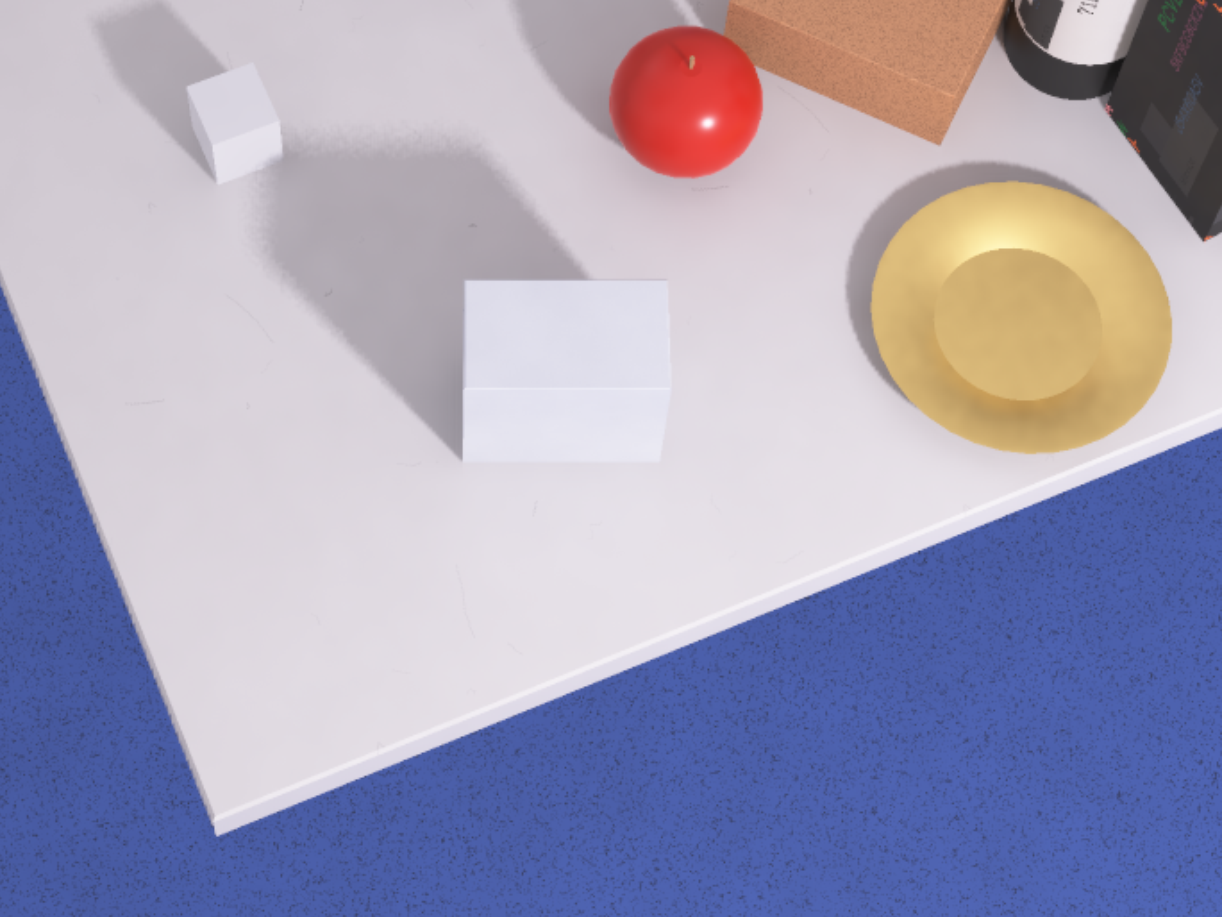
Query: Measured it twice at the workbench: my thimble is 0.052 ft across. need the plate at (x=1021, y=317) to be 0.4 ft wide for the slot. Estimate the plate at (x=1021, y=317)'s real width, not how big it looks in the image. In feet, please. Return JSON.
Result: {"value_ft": 0.5}
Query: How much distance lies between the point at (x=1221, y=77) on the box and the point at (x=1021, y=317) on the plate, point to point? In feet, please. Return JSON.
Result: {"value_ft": 0.6}
